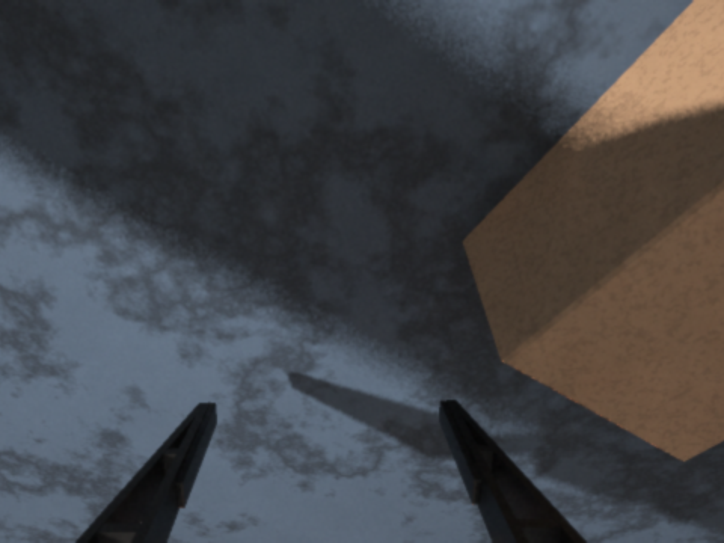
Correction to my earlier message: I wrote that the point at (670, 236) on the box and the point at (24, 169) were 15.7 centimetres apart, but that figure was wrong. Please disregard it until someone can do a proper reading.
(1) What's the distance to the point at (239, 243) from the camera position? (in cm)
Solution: about 15 centimetres
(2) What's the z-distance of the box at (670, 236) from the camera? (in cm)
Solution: about 9.1 centimetres
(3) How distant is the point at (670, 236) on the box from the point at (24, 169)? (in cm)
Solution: about 15.8 centimetres
